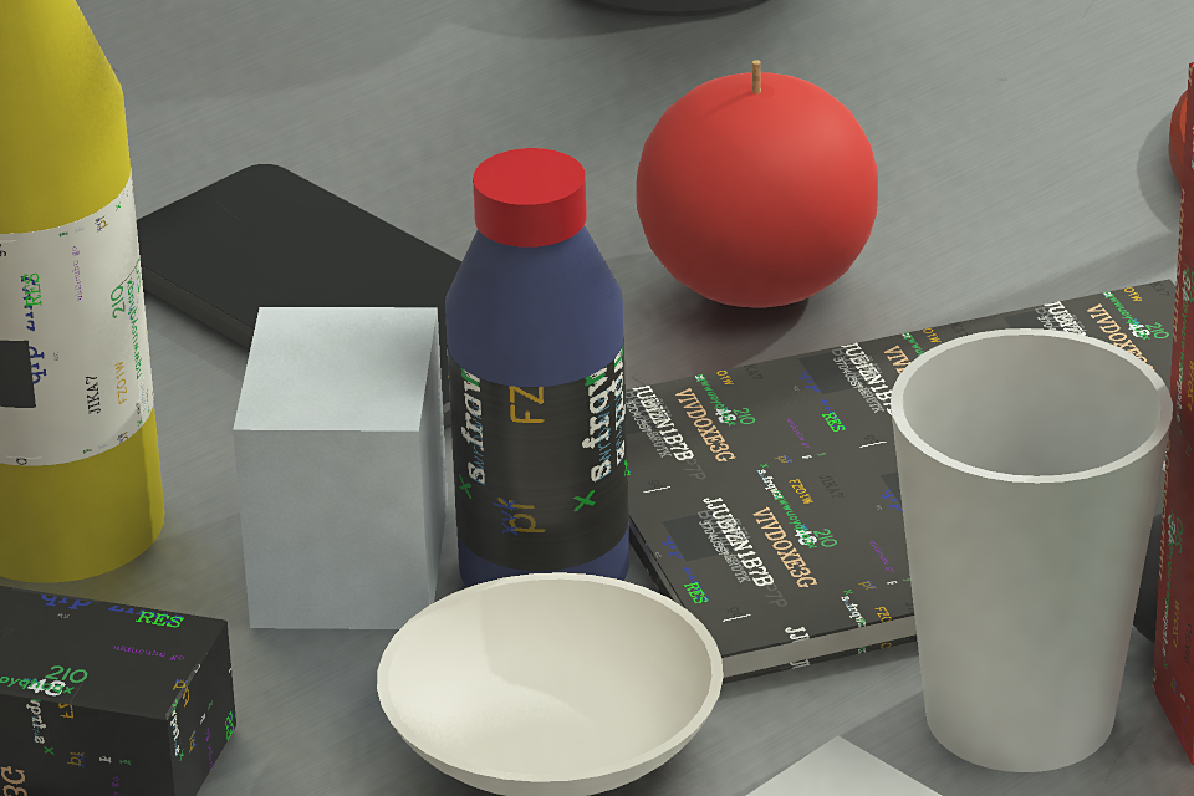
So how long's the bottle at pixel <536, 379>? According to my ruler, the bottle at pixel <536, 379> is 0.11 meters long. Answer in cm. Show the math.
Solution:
Physical span = 11.0 cm, as given
Answer: 11.0 cm
